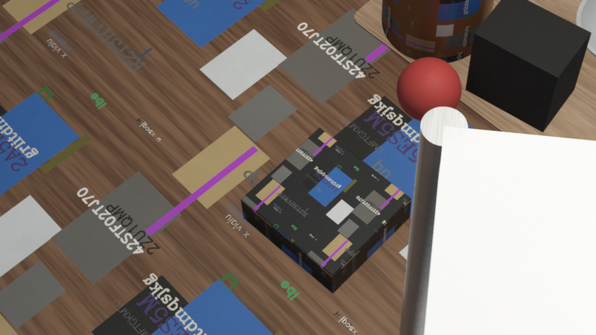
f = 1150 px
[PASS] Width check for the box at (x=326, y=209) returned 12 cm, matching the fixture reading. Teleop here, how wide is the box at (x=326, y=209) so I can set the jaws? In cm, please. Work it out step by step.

Physical size = 12.0 cm (your figure)
So the width is 12.0 cm.
